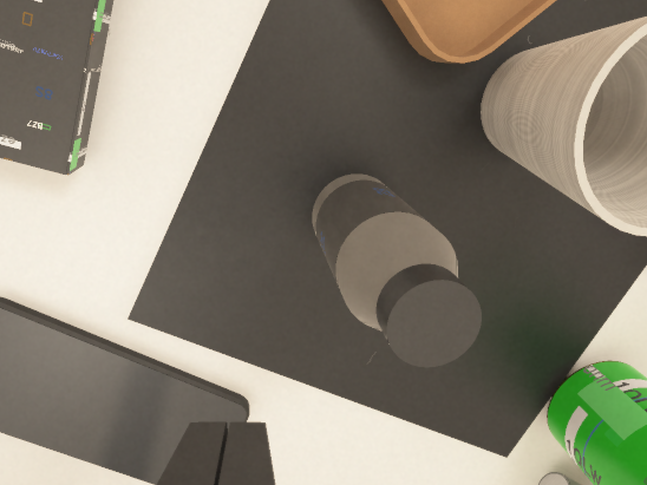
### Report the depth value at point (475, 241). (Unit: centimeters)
28 cm

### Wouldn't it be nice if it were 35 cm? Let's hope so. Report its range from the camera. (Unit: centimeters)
28 cm

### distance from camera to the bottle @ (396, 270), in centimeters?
17 cm

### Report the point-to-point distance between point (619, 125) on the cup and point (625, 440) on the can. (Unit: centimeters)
16 cm

